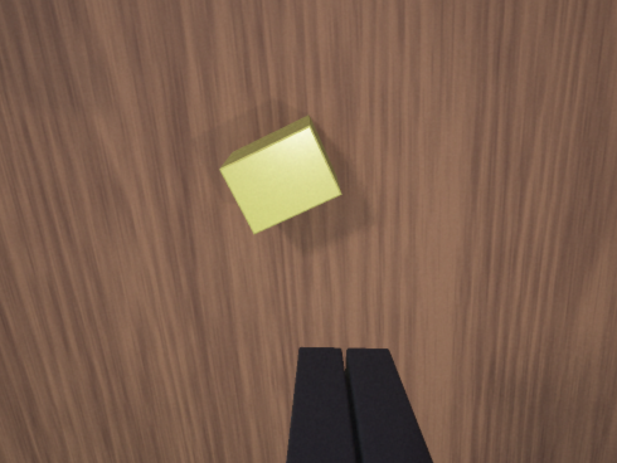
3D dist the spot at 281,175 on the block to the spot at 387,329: 7 in
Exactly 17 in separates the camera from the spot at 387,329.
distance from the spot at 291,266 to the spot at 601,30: 11 in
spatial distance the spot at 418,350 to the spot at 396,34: 10 in
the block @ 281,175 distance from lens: 13 in
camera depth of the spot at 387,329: 17 in
